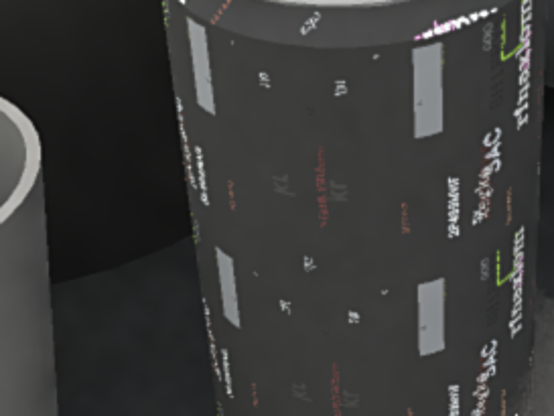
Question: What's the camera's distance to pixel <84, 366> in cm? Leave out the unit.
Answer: 40.9

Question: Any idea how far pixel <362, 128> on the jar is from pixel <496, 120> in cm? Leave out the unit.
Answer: 2.9

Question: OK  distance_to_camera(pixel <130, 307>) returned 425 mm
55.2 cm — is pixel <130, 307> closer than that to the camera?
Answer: Yes

